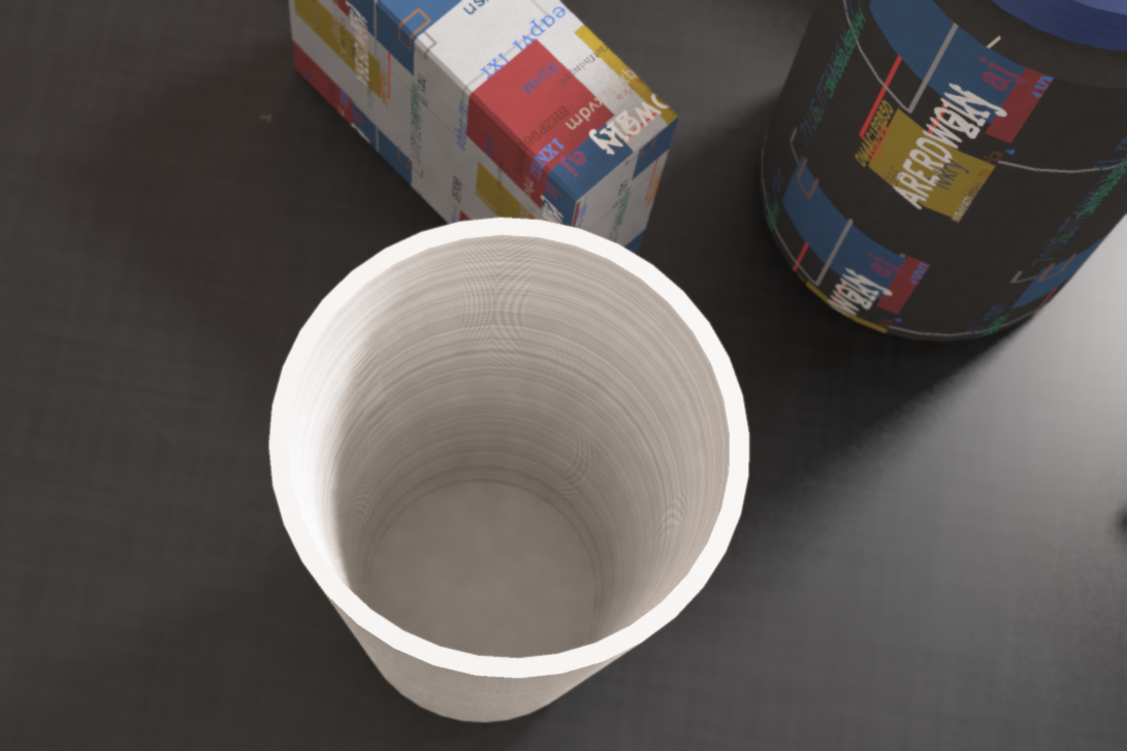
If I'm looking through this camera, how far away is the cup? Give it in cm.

43.2

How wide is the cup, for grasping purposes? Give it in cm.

7.5

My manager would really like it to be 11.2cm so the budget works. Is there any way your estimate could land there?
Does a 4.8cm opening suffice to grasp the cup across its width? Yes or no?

no

